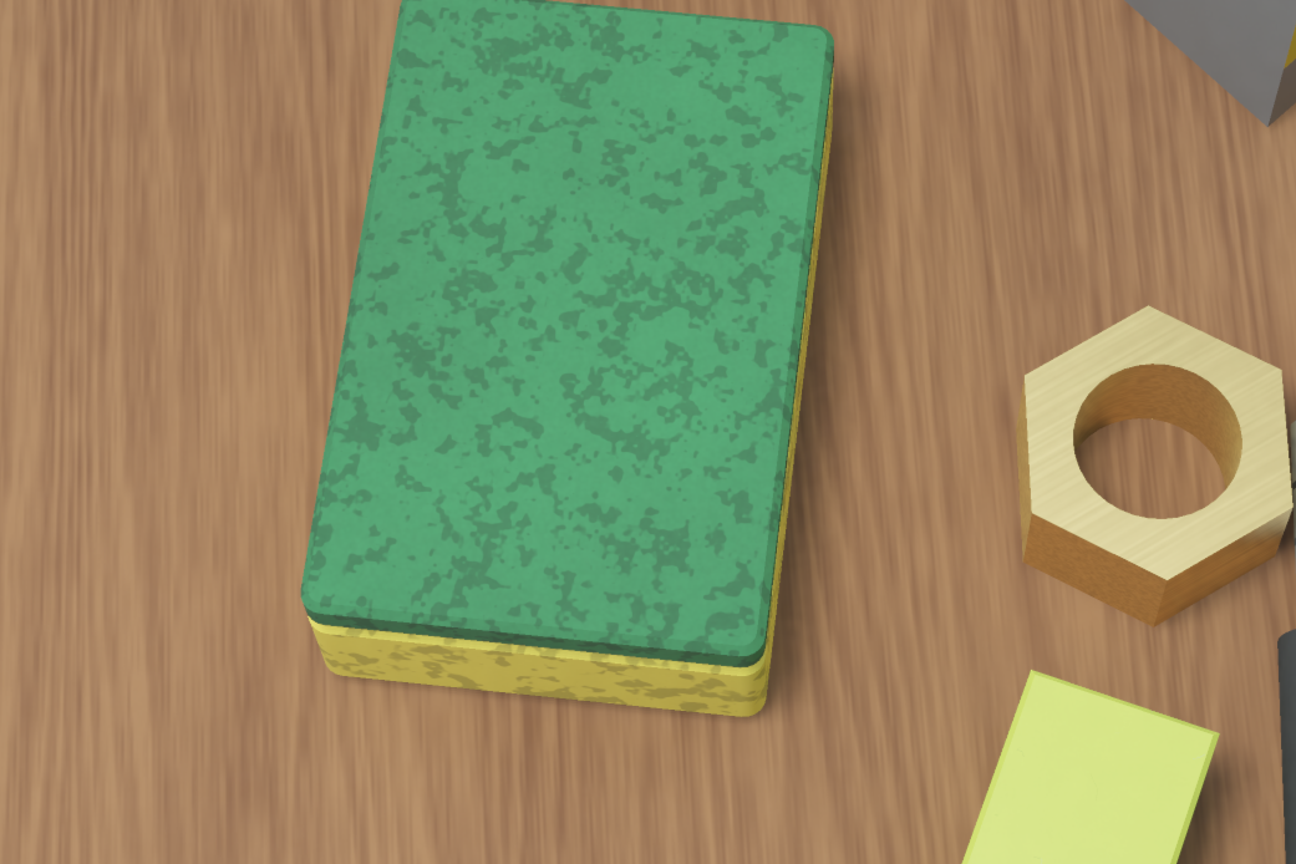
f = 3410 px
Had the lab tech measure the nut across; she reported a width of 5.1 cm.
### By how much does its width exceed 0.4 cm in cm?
4.7 cm

